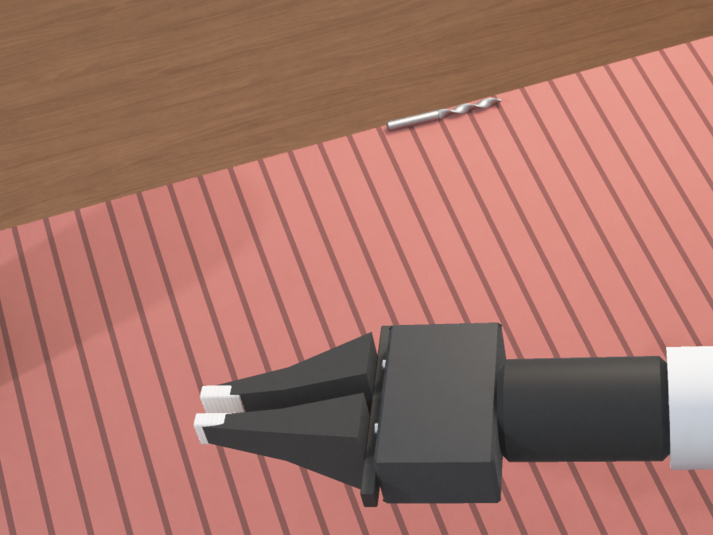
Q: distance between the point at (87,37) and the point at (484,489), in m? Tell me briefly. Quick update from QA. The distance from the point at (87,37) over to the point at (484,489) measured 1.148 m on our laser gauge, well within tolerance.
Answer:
1.148 m, as you mentioned.
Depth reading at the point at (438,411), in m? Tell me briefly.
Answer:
0.45 m.
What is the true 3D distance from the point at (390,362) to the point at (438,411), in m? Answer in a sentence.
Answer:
It comes to 0.026 m.
